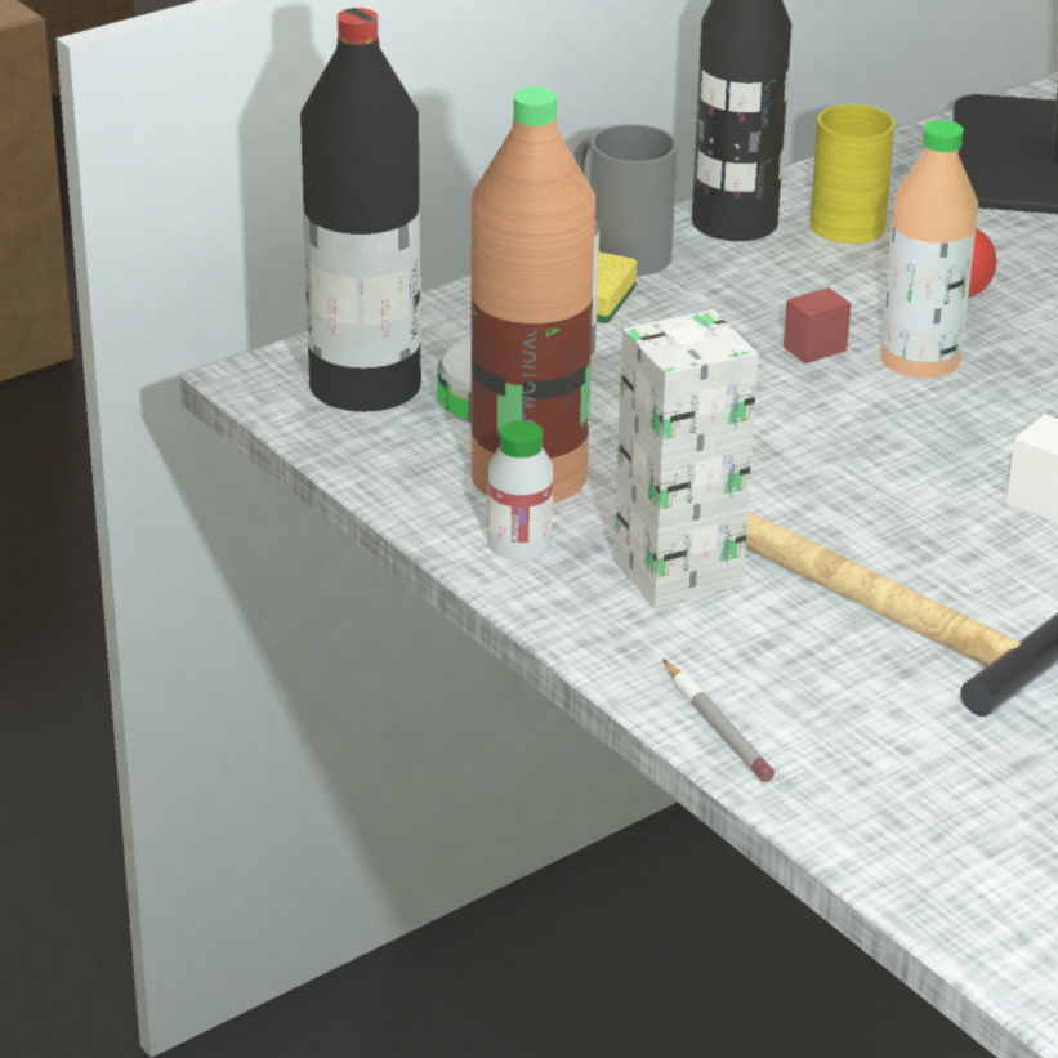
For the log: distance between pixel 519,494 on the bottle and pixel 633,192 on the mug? It's about 0.44 meters.
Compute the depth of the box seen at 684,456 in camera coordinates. Roughly 1.99 meters.
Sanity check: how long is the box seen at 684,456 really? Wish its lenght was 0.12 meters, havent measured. 0.2 meters.
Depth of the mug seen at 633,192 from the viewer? The mug seen at 633,192 sits about 2.41 meters away.
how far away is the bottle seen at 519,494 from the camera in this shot I'd say 2.07 meters.
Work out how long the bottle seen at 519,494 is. It's about 0.1 meters long.
